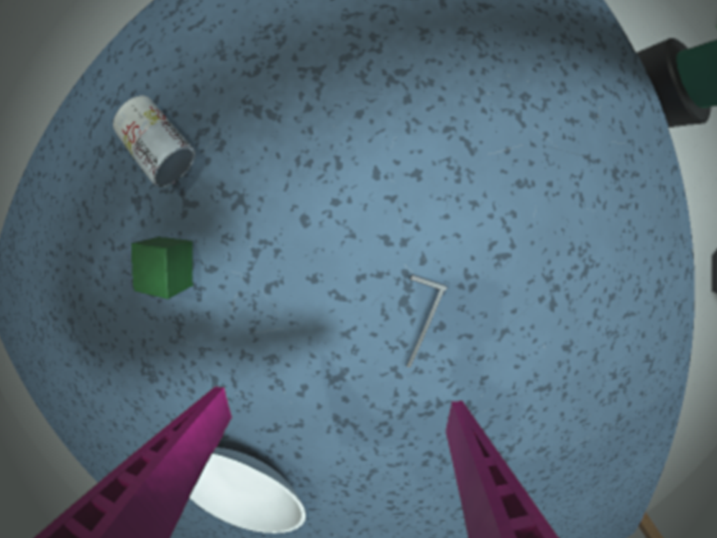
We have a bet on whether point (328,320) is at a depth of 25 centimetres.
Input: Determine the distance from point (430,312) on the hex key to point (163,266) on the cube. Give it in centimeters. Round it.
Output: 17 centimetres
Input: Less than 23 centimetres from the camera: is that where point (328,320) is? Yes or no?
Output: Yes
